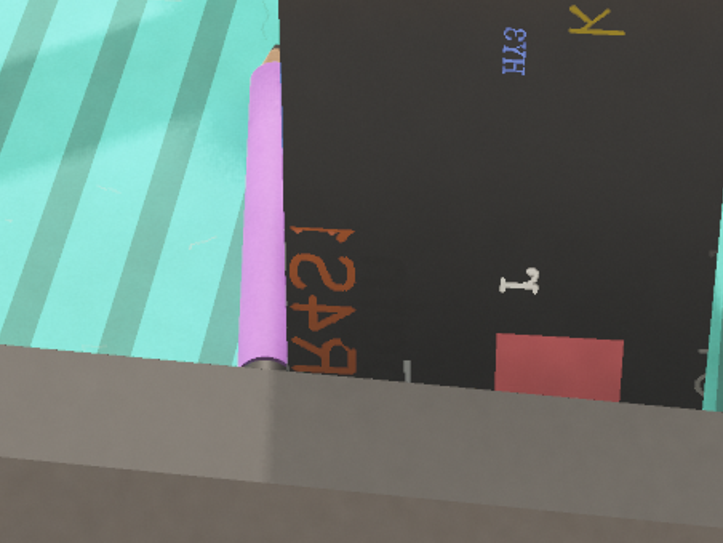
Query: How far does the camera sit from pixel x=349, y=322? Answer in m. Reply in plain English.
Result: 0.418 m.
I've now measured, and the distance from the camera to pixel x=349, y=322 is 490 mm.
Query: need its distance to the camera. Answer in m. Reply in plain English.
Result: The camera is 0.49 m from pixel x=349, y=322.
